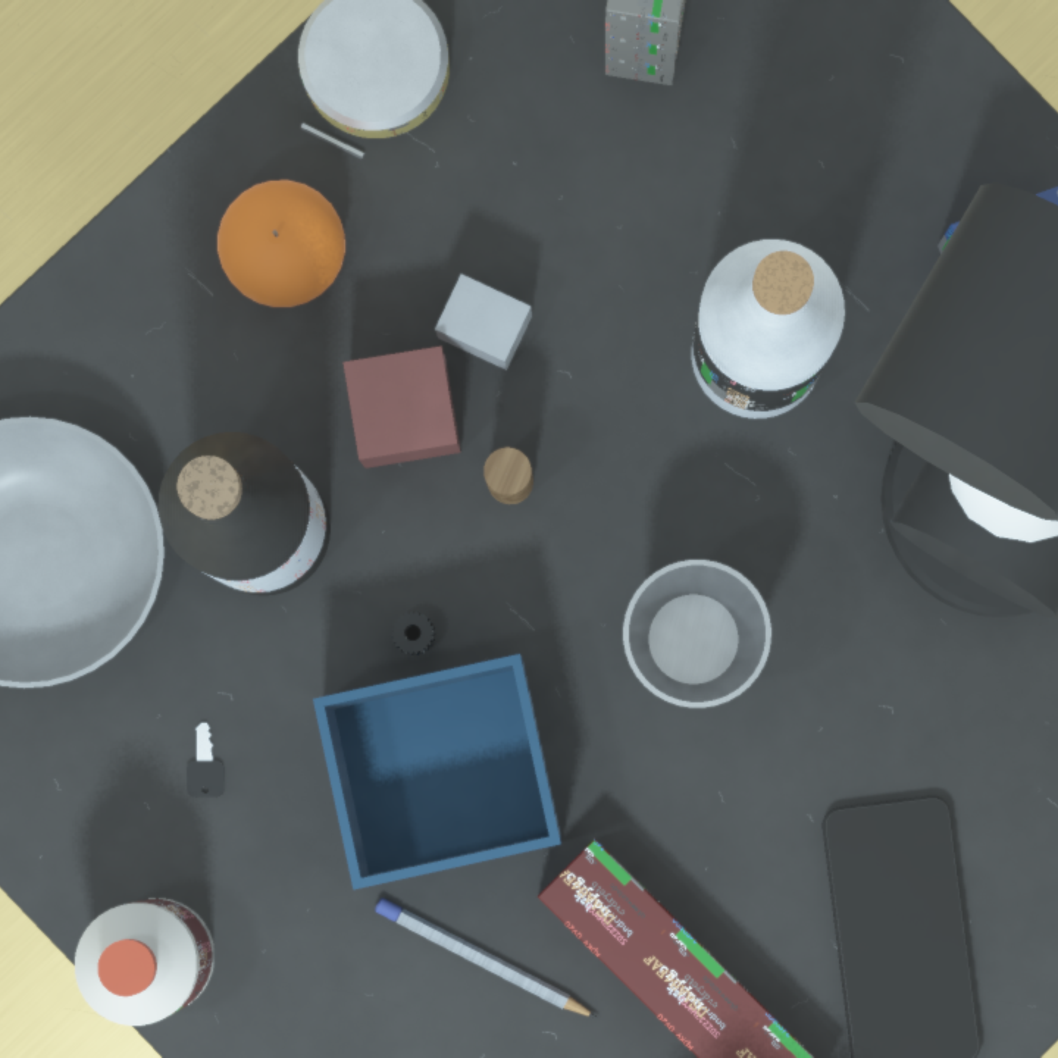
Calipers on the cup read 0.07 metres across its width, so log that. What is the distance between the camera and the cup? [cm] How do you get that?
True span ~ 7.0 cm, as given
Edges: (623, 634), (770, 634)
Span in pixels = 770 - 623 = 147 px
Focal length ~ 3640 px
Depth = focal length * true span / span in pixels = 3640 * 7.0 / 147 = 173.3 cm
